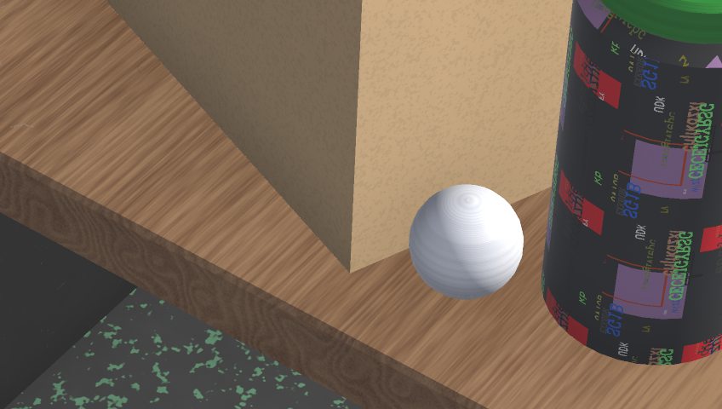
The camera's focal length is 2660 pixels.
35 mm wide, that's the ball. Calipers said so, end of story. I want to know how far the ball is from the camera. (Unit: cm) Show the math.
Actual span ~ 3.5 cm, as given
Edges: (425, 201), (505, 281)
Span in the image = sqrt((505 - 425)**2 + (281 - 201)**2) = 113 px
Depth = focal length * actual span / span in the image = 2660 * 3.5 / 113 = 82.4 cm
